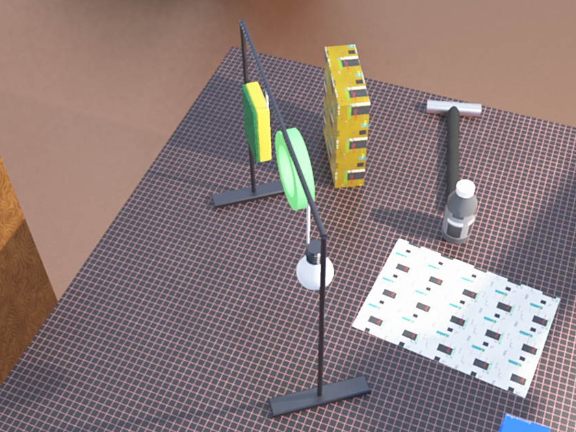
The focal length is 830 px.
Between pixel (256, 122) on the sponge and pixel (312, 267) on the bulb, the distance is 24.6 cm.
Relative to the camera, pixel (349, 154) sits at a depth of 153.5 cm.
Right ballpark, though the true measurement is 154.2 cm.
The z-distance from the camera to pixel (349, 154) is 154.2 cm.
